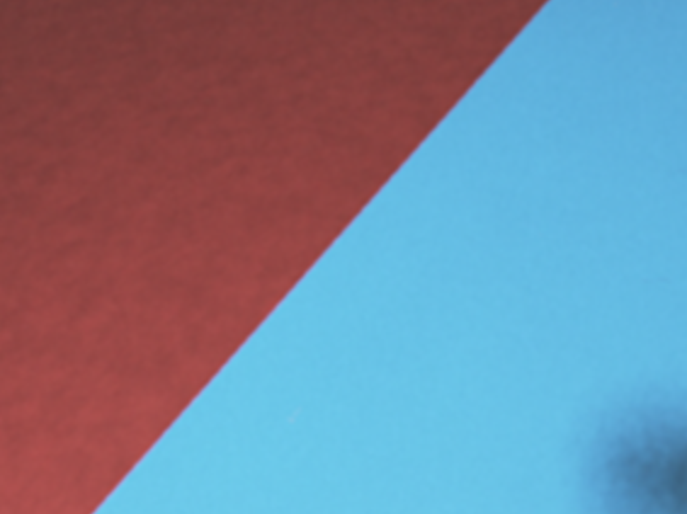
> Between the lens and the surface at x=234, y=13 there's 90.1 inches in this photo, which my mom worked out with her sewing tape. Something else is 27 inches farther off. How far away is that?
117.1 inches
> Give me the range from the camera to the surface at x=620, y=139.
Roughly 11.6 inches
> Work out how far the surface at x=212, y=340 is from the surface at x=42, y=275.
Roughly 19.8 inches
